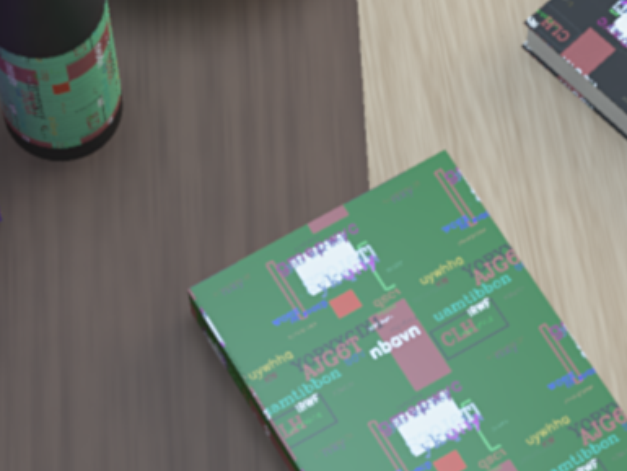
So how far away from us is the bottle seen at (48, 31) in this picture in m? 1.27 m
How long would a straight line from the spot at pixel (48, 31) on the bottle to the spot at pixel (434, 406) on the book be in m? 0.24 m
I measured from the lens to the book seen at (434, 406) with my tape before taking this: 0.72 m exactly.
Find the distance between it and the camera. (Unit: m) 0.72 m
